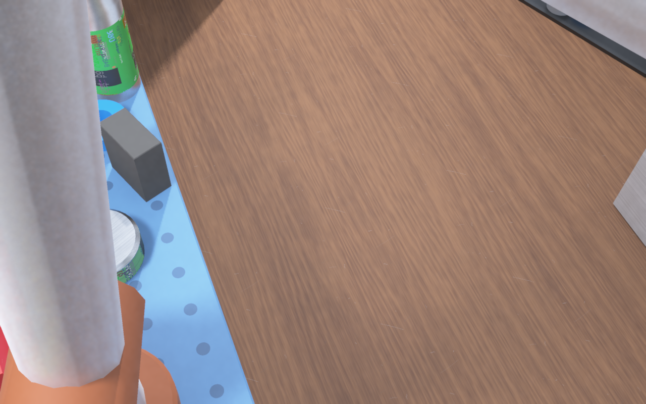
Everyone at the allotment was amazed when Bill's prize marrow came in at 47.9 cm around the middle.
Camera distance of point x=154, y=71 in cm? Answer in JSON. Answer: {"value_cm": 178.2}
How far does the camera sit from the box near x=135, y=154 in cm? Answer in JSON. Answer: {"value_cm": 75.5}
